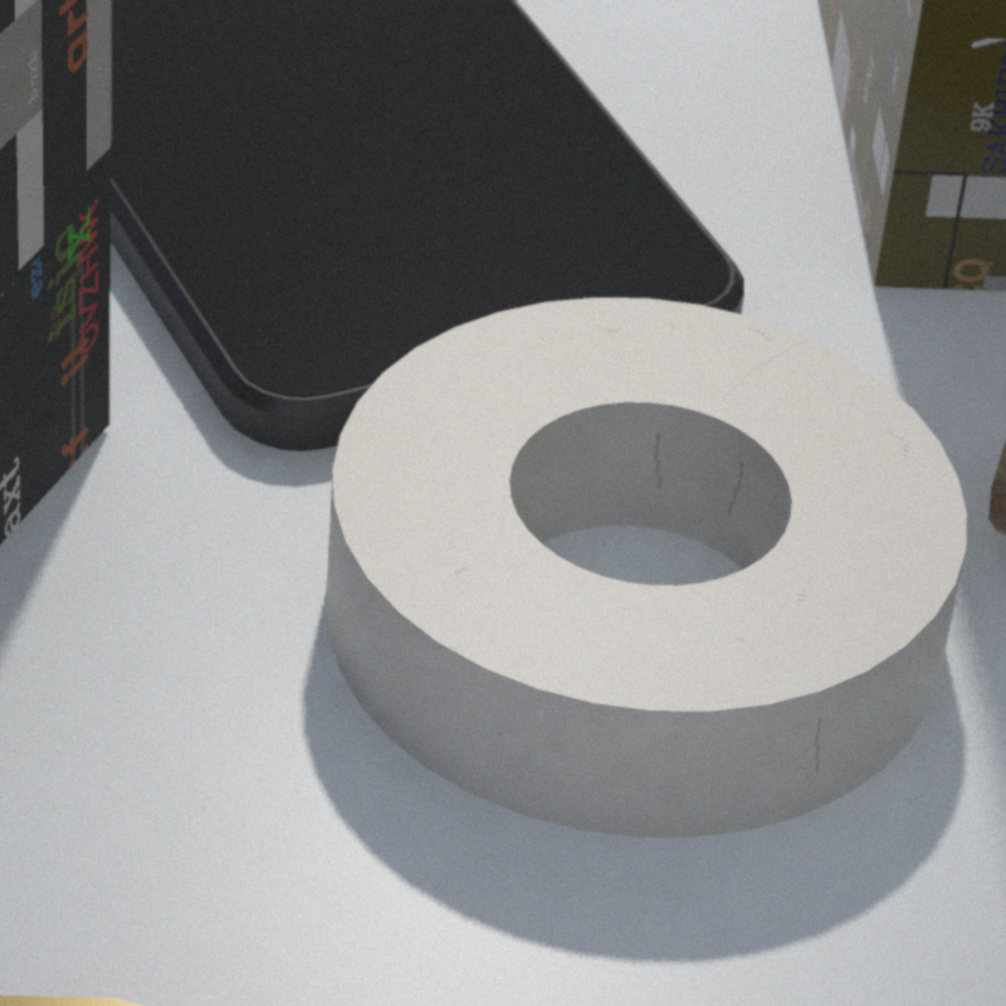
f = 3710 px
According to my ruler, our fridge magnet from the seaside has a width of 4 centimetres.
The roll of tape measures 7 centimetres across.
